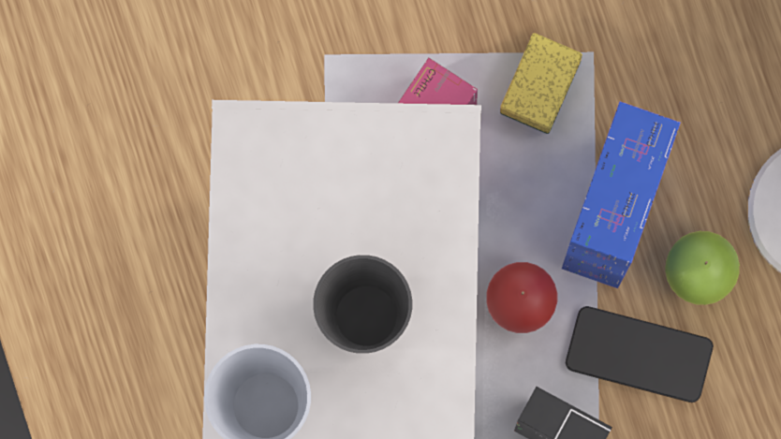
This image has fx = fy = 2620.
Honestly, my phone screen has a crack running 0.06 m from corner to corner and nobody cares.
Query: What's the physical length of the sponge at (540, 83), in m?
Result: 0.09
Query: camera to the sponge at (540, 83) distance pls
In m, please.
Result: 2.76
